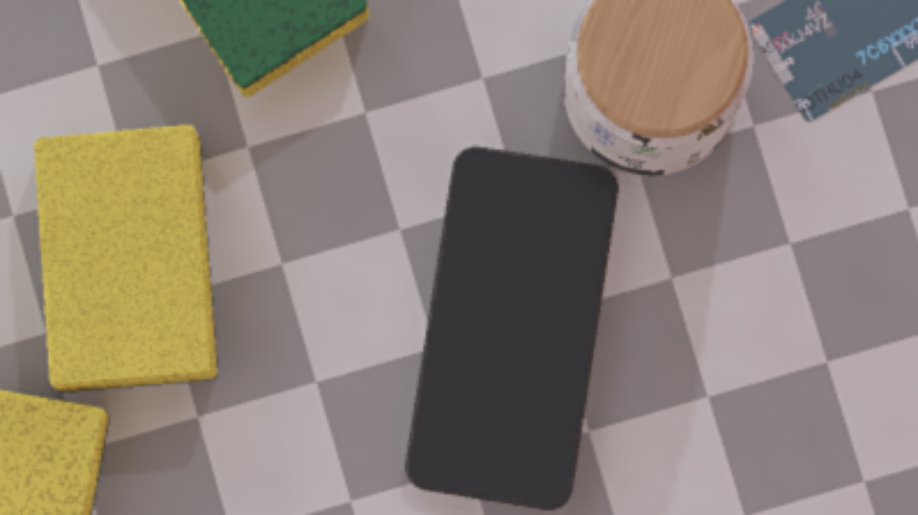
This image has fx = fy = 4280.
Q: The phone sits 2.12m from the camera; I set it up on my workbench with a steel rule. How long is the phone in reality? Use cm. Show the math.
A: Depth: about 212.0 cm (from the question)
Endpoints: (485, 500), (539, 157)
Size in pixels = sqrt((539 - 485)^2 + (500 - 157)^2) = 347 px
Real size = depth * size in pixels / focal length = 212.0 * 347 / 4280 = 17.2 cm
